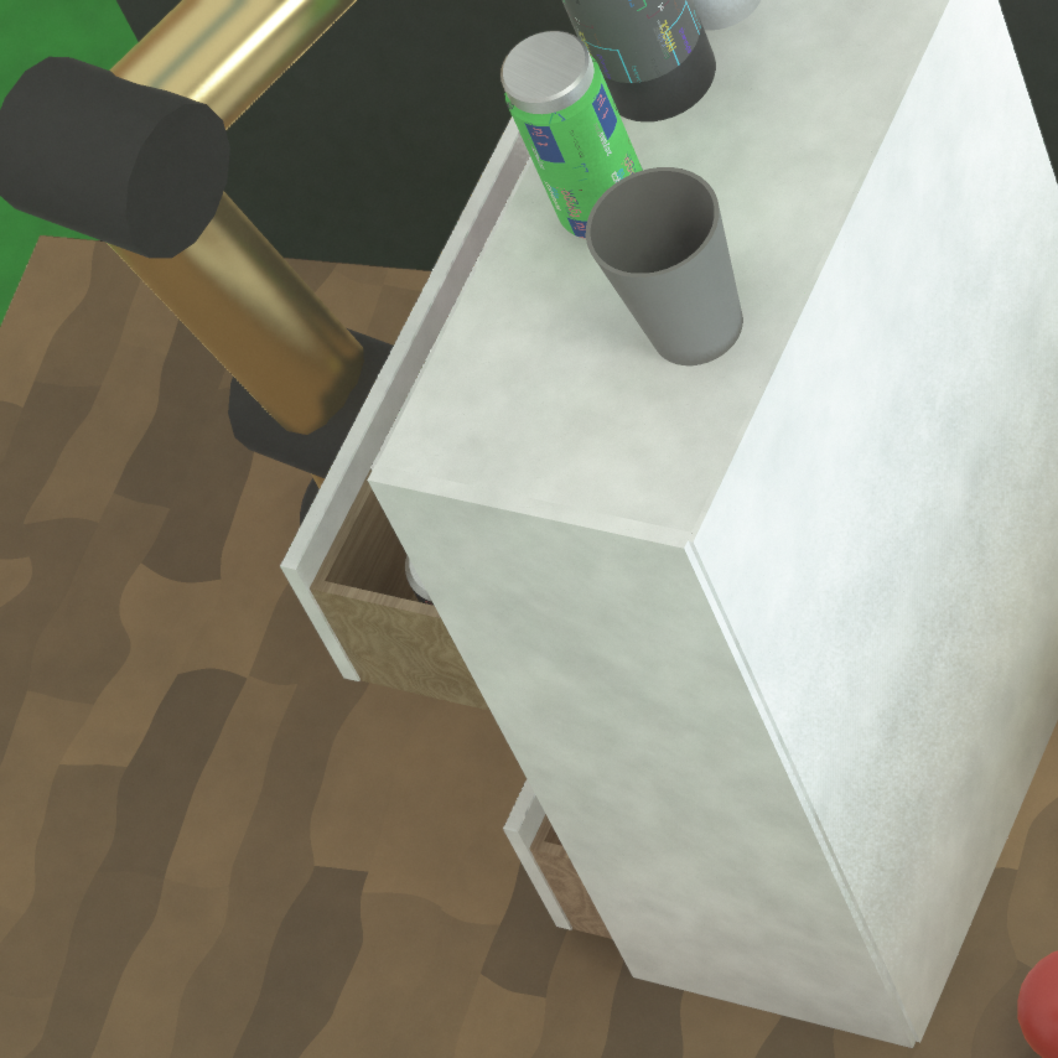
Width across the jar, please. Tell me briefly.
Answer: Around 0.06 m, I'd say.
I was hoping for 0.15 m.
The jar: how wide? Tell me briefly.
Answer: Just about 0.06 m.
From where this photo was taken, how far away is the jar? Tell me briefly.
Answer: Maybe 3.18 m.
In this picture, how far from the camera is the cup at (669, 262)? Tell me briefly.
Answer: 3.21 m, roughly.
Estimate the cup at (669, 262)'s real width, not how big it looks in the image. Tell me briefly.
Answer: The cup at (669, 262): about 0.07 m.
